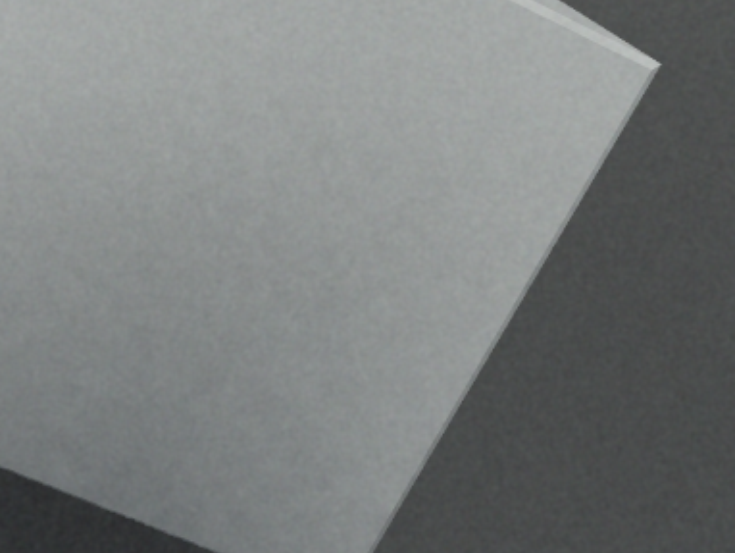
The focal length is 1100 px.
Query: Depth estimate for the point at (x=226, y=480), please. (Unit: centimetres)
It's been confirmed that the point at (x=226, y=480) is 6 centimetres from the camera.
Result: 6 centimetres
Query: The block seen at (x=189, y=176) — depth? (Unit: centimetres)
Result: ~5 centimetres
